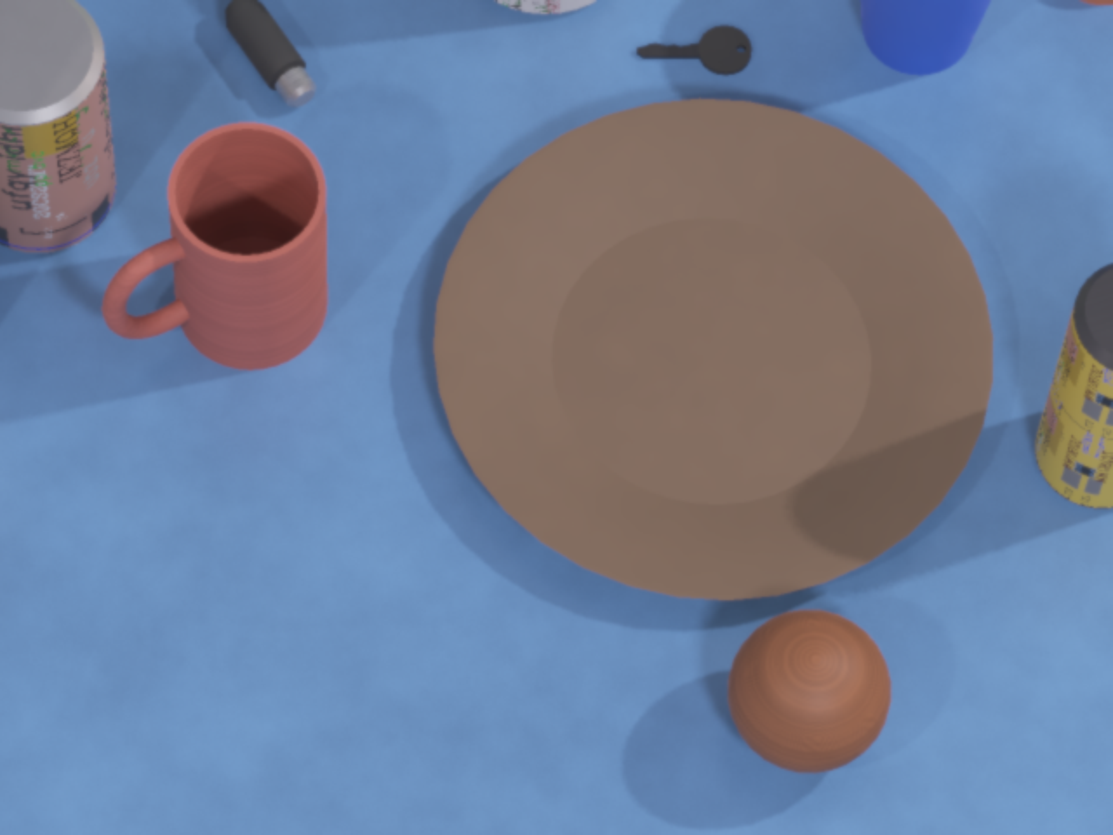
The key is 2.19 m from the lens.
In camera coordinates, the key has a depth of 2.19 m.
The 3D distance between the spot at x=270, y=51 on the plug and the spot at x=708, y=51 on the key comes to 0.19 m.
